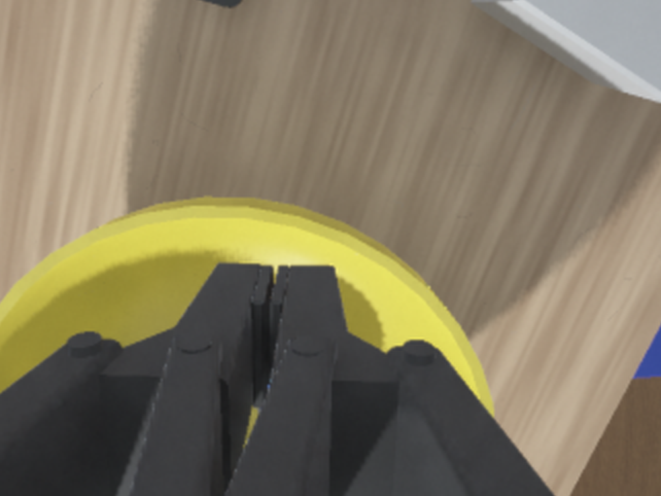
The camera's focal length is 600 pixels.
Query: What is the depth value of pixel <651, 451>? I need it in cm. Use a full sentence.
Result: In camera coordinates, pixel <651, 451> has a depth of 128.5 cm.
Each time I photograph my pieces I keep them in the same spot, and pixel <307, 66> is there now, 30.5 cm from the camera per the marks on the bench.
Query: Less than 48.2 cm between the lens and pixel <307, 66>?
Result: yes
